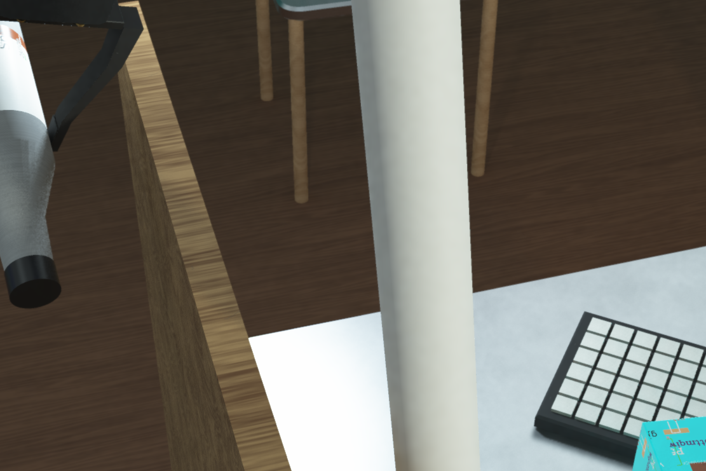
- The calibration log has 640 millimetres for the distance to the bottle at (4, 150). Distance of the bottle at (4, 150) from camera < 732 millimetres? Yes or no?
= Yes.
